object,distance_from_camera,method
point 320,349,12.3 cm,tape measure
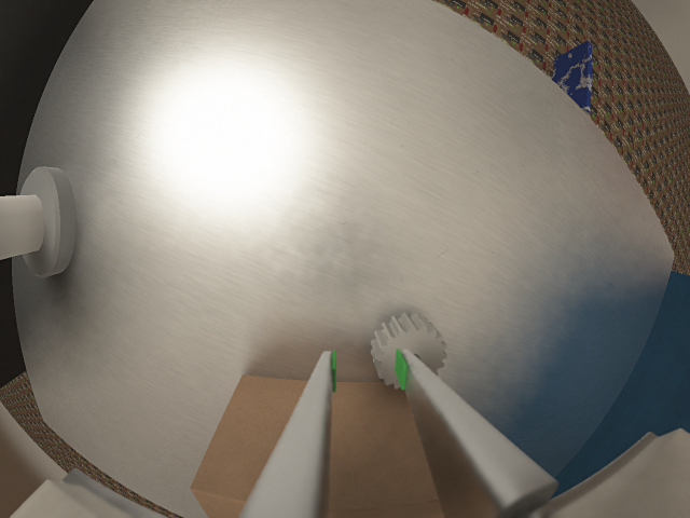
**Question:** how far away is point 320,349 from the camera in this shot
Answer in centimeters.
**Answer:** 12.3

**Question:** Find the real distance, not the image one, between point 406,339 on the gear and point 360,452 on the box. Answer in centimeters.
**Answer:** 5

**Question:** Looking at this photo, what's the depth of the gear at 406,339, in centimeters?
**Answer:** 10.8

